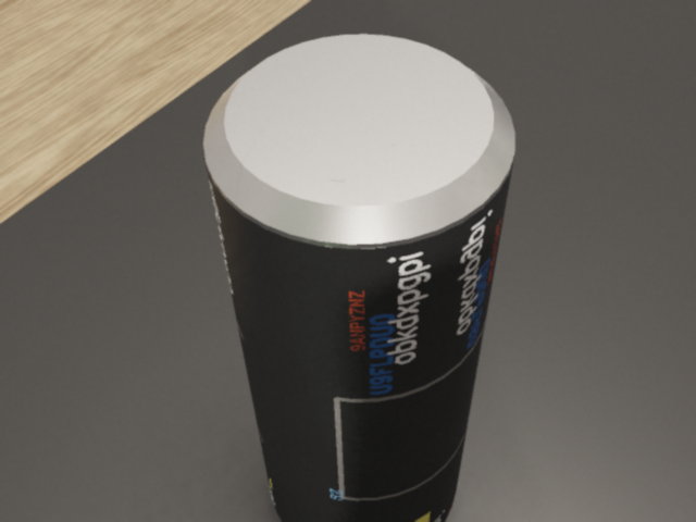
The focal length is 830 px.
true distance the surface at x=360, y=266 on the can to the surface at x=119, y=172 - 223 millimeters.
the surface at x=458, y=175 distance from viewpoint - 129 millimeters.
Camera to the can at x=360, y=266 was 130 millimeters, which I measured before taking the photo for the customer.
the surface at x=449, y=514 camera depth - 235 millimeters.
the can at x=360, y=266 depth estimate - 130 millimeters.
